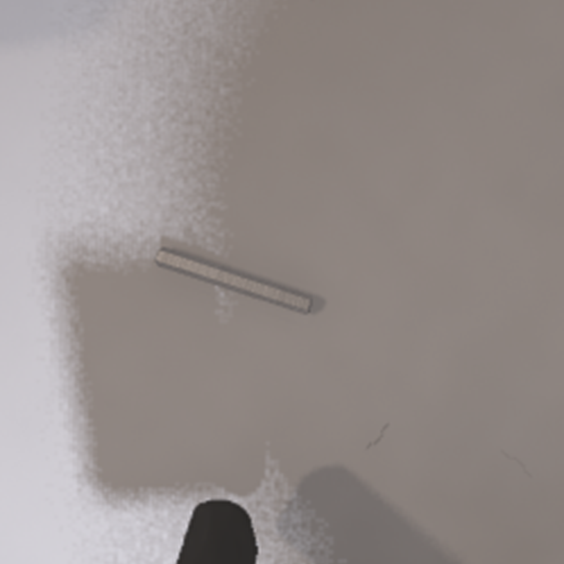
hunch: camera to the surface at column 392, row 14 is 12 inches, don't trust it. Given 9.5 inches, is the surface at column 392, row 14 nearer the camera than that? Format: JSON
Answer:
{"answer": true}
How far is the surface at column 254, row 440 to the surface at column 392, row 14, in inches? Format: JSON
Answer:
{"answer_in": 4.3}
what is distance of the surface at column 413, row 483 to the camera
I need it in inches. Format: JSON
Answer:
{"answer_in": 5.7}
